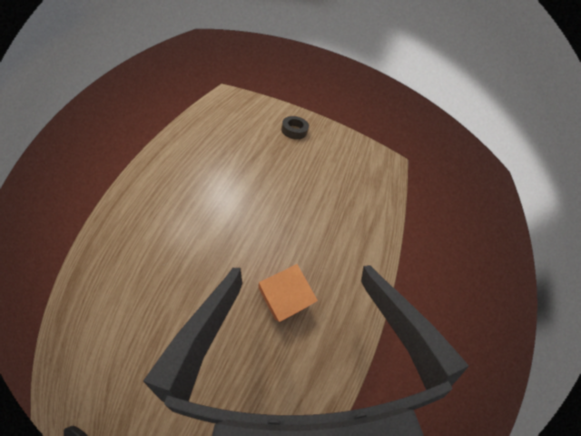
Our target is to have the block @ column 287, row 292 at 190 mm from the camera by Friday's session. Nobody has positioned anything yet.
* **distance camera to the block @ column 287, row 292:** 209 mm
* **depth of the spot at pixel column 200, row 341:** 96 mm
